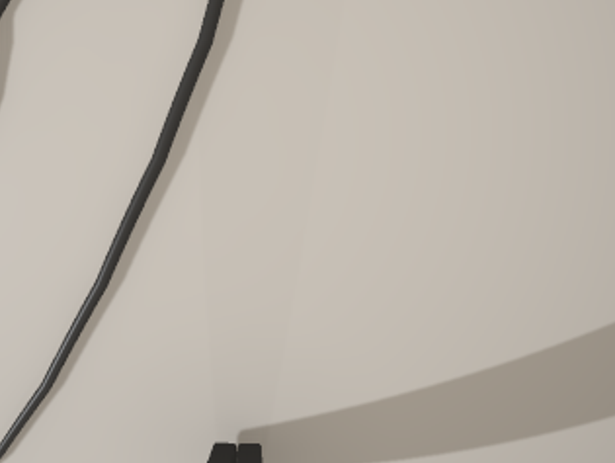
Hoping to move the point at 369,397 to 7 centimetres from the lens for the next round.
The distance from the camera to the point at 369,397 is 12.2 centimetres.
